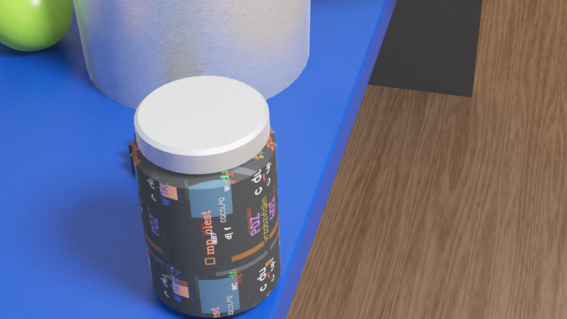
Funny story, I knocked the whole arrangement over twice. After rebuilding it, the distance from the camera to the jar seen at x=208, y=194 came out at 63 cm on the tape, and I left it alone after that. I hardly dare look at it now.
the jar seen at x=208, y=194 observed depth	63 cm
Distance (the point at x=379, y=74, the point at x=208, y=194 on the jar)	231 cm
